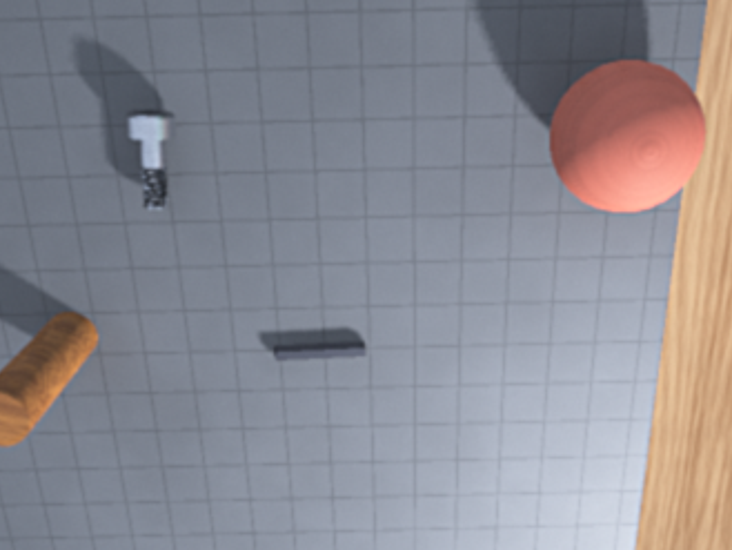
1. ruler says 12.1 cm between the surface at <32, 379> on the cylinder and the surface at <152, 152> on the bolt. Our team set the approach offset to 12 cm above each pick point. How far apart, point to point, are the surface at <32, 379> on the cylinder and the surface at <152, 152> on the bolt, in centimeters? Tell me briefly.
12.1 centimeters
